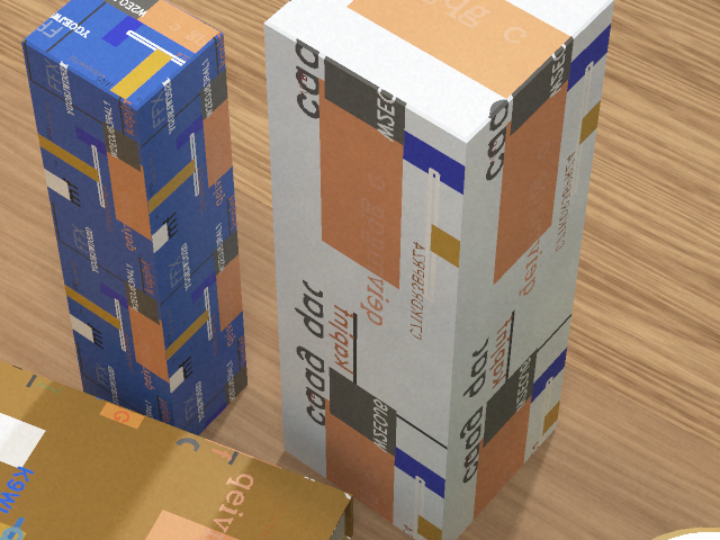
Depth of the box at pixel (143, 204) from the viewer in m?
The range from the camera to the box at pixel (143, 204) is 0.64 m.
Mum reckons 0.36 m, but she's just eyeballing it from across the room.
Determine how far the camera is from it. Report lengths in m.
The camera is separated from the box at pixel (143, 204) by 0.64 m.
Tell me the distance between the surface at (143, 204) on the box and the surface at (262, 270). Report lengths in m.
In the real scene, the surface at (143, 204) on the box and the surface at (262, 270) are separated by 0.164 m, point to point.
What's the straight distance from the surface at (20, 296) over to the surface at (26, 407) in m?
Going straight from the surface at (20, 296) to the surface at (26, 407) covers 0.075 m.
